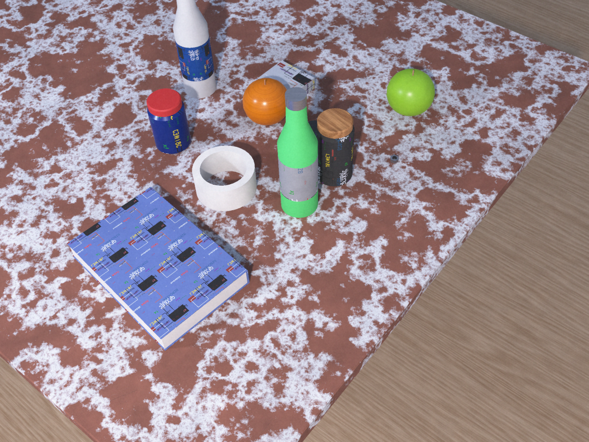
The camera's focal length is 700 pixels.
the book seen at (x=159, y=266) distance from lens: 1028 millimeters
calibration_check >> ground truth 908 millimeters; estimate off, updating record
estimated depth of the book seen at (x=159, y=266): 908 millimeters
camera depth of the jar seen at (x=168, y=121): 1016 millimeters
